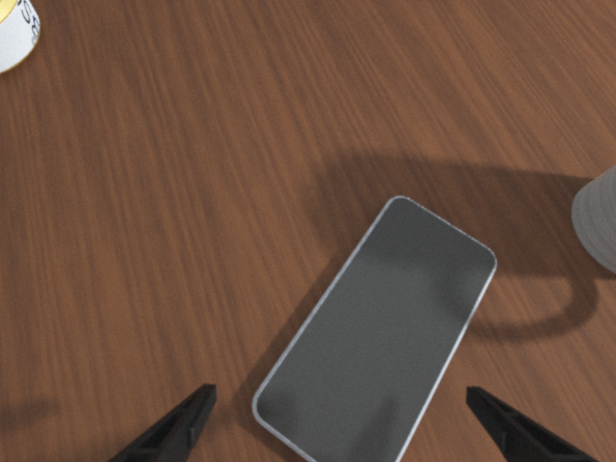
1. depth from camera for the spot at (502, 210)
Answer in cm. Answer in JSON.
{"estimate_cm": 25.7}
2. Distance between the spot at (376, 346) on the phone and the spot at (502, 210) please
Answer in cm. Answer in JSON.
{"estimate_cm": 12.6}
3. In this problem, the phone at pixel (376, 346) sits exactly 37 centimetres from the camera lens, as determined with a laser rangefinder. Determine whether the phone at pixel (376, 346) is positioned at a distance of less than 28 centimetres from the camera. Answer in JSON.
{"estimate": false}
